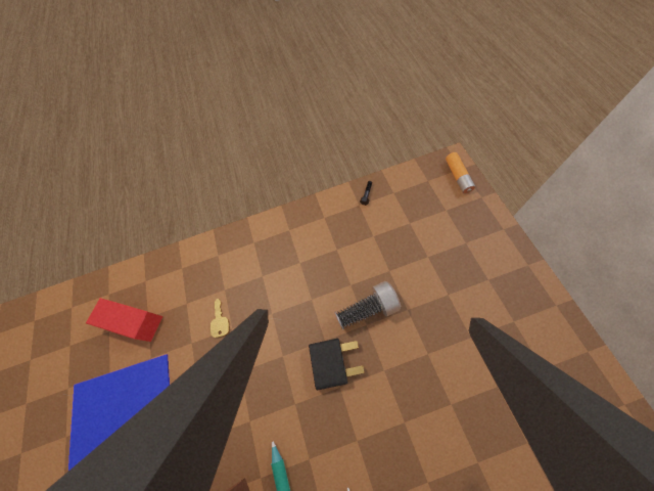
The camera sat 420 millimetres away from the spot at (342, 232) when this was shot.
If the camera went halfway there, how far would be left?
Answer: 210 millimetres
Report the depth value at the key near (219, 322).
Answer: roughly 383 millimetres
